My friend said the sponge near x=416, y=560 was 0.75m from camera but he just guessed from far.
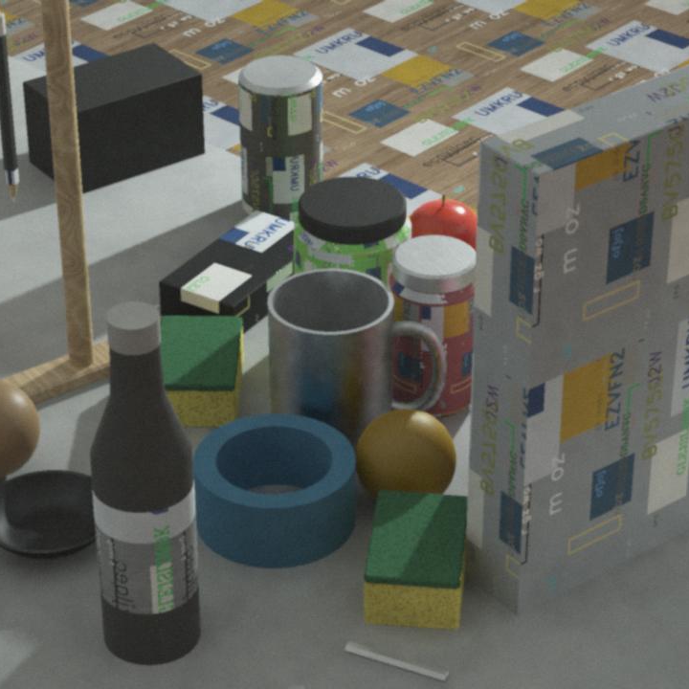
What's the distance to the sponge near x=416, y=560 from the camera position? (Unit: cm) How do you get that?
Physical size ≈ 5.9 cm
Edges: (368, 556), (464, 563)
Apparent size = √((464 - 368)² + (563 - 556)²) = 96 px
Focal length ≈ 2290 px
Depth = focal length × physical size / apparent size = 2290 × 5.9 / 96 = 140.7 cm
